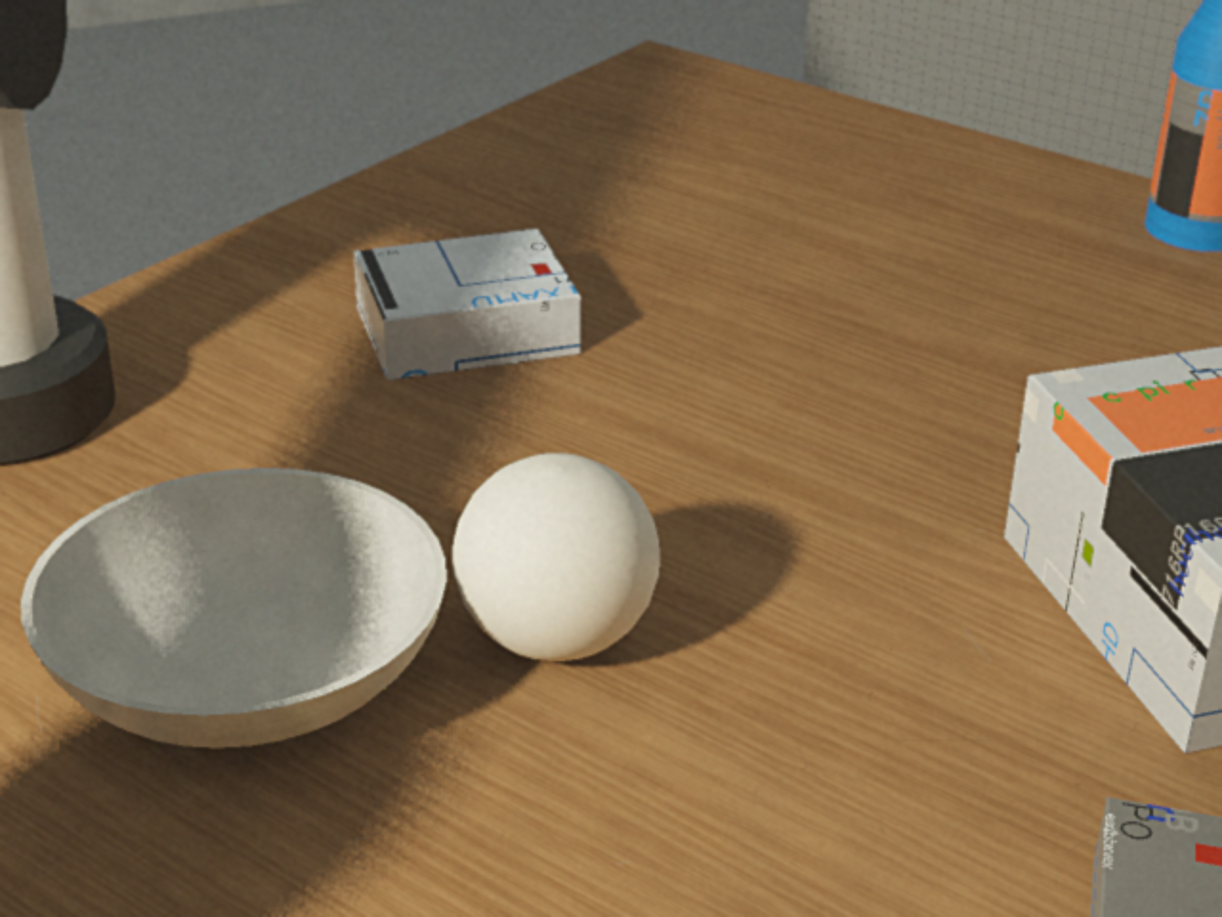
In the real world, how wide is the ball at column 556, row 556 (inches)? 2.5 inches
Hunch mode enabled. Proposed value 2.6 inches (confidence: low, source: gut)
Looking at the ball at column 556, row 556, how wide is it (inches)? 2.5 inches
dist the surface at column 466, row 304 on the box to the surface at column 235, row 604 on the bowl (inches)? 7.3 inches
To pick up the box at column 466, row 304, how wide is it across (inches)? 3.6 inches
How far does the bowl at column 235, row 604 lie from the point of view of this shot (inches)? 25.3 inches
